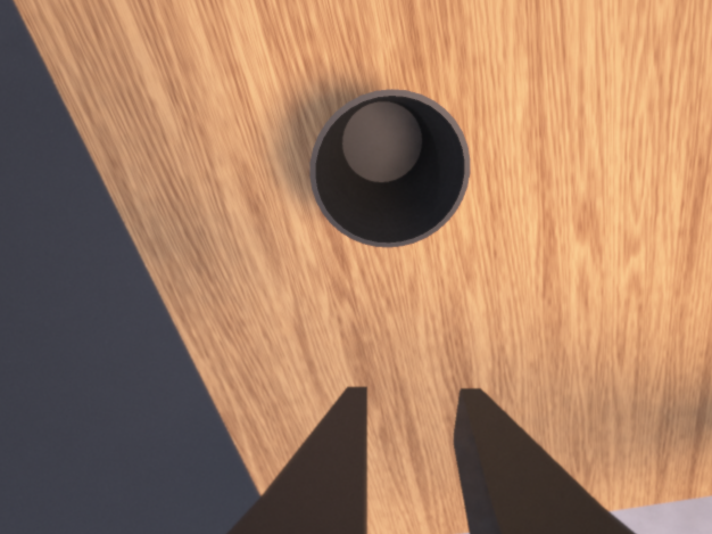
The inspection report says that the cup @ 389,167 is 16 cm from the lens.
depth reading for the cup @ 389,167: 16 cm
